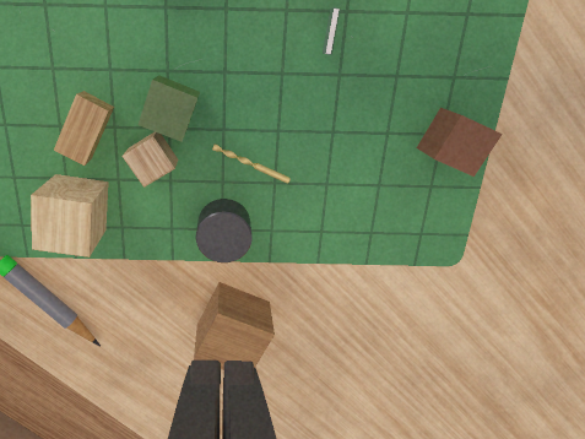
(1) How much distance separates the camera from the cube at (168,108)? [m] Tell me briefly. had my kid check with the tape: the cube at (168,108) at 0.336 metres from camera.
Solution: 0.336 metres from the camera.
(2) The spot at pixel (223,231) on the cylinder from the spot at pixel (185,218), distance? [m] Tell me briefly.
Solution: 0.05 metres
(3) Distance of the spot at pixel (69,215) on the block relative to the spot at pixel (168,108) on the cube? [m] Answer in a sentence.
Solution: I get 0.114 metres.
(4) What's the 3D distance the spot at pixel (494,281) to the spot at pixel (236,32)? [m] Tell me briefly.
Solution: 0.339 metres
